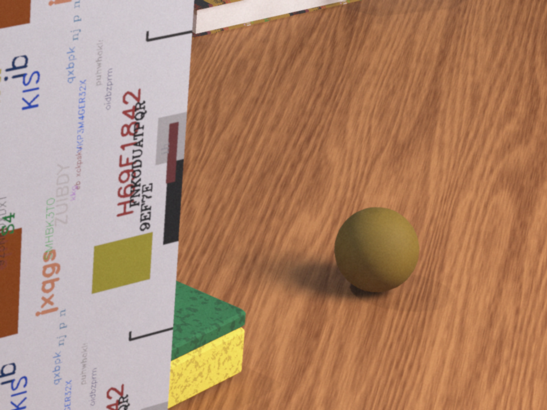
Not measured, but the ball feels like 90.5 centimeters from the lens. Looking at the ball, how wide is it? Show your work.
Distance ~ 109.5 cm
Endpoints: (334, 249), (419, 249)
Size in the image = 419 - 334 = 85 px
Focal length ~ 2910 px
Physical size = distance * size in the image / focal length = 109.5 * 85 / 2910 = 3.2 cm
